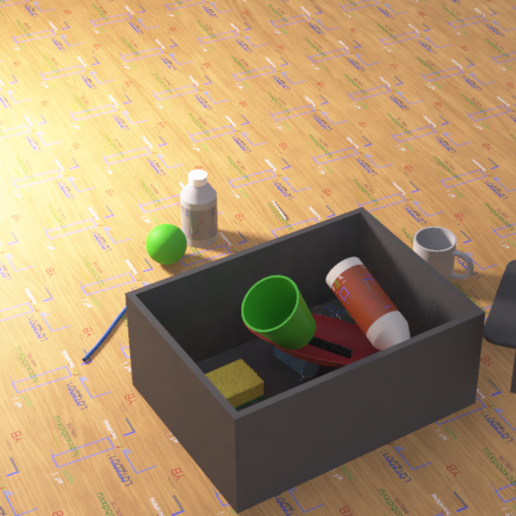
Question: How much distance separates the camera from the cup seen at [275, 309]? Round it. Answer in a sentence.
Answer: The depth is 6 ft.

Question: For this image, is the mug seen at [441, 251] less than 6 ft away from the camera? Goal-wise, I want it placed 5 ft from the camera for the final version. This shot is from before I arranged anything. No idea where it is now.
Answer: No.

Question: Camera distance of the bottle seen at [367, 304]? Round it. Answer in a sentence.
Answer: It's roughly 7 ft from the lens.

